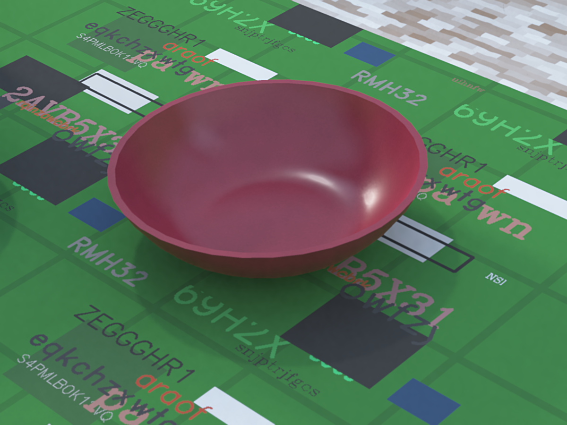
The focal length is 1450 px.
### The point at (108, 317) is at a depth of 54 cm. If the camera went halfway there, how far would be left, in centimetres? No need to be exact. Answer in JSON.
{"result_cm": 27}

